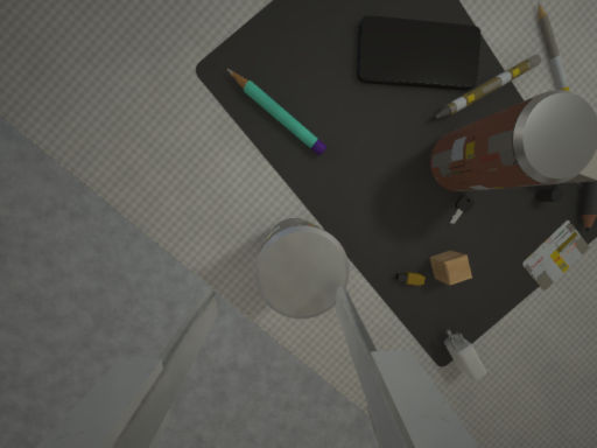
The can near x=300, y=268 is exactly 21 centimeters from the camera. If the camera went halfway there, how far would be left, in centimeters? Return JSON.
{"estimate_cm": 10.5}
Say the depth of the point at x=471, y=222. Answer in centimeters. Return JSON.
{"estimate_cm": 36.1}
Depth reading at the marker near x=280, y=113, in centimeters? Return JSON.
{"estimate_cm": 30.9}
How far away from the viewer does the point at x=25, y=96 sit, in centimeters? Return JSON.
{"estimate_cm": 29.9}
